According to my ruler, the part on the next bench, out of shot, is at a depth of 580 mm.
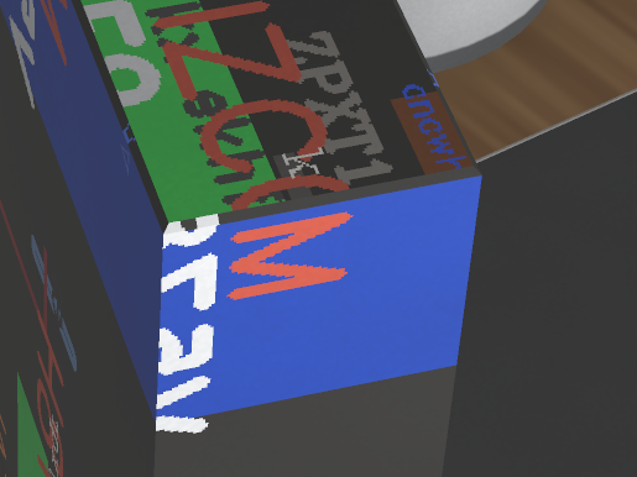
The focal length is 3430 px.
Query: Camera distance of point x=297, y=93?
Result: 379 mm
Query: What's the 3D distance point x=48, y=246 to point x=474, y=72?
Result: 187 mm
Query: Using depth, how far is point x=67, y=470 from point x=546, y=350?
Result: 123 mm
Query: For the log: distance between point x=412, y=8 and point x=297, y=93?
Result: 214 mm
